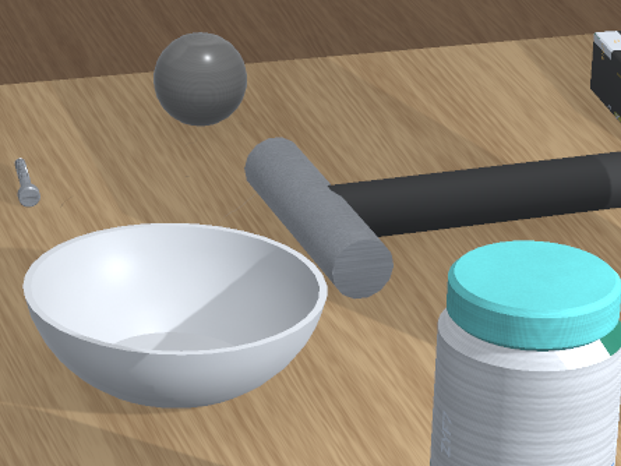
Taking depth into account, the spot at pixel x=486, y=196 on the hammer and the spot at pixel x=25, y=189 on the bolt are 0.198 m apart.
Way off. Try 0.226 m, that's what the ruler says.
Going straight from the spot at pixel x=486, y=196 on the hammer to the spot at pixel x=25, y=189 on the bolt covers 0.226 m.
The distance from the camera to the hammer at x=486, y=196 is 1.659 m.
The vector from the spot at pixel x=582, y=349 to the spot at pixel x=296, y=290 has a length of 0.275 m.
